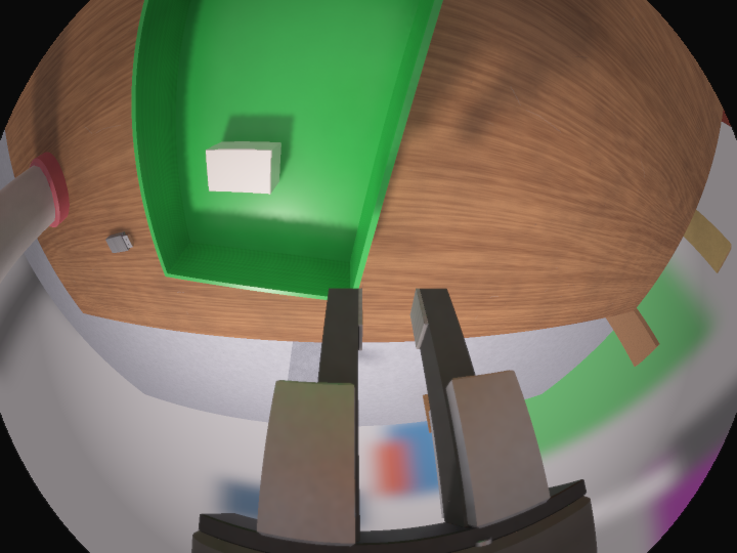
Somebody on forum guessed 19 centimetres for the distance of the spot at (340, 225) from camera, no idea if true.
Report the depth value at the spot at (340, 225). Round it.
17 centimetres.

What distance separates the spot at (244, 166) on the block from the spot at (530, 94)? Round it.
19 centimetres.

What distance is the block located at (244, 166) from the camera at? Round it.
12 centimetres.

